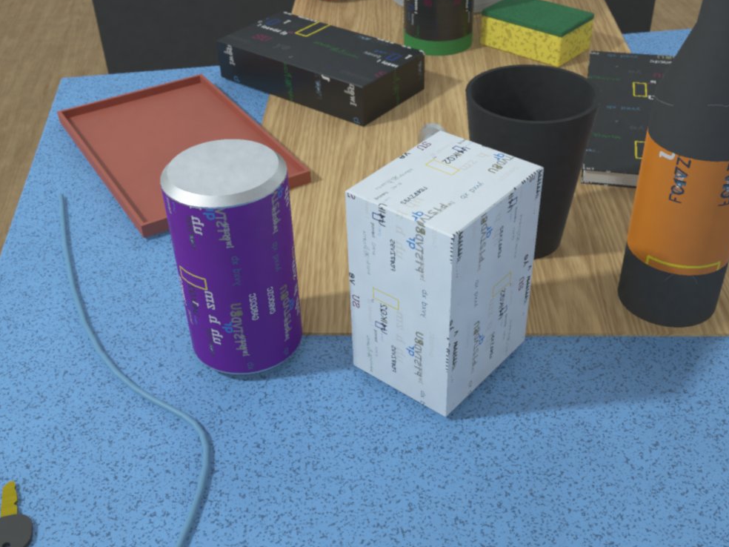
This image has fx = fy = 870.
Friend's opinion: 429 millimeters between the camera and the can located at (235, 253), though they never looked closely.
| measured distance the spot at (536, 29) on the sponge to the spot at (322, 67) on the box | 216 millimeters |
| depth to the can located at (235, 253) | 449 millimeters |
